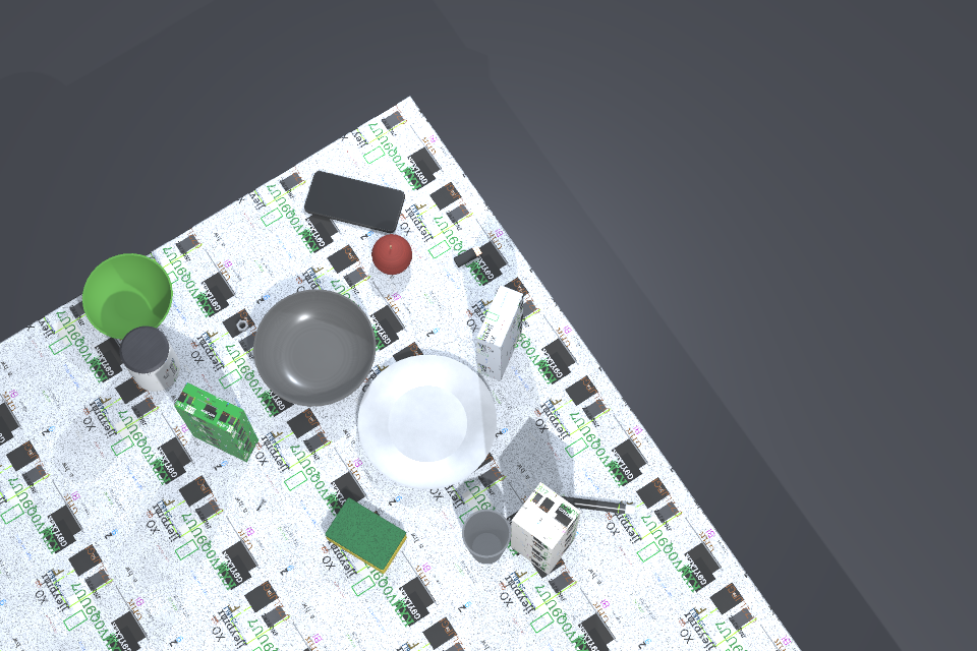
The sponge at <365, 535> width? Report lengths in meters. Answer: approximately 0.07 m
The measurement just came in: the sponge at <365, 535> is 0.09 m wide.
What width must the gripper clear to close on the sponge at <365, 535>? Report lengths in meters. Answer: 0.09 m
